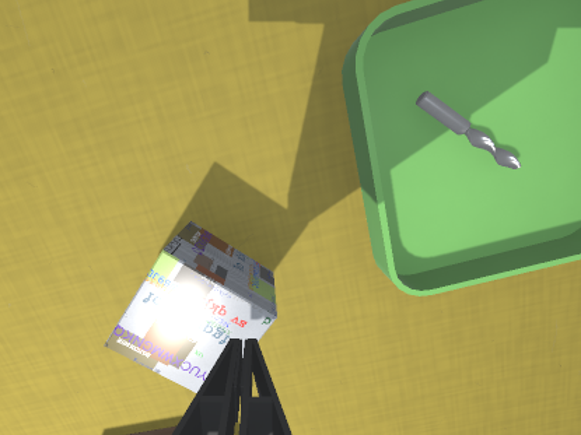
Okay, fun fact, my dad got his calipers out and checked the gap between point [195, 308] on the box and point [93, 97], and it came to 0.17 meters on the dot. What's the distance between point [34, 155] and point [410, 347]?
I get 0.363 meters.
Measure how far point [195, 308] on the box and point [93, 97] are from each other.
The answer is 0.17 meters.
